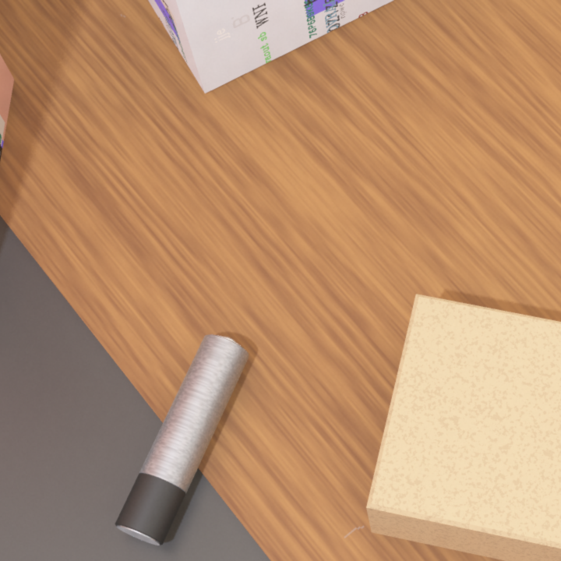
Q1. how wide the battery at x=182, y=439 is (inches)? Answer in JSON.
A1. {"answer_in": 0.4}

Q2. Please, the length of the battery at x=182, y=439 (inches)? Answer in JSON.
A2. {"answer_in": 1.8}

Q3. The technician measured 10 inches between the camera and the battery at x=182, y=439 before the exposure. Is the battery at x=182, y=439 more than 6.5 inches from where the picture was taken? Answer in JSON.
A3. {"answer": true}

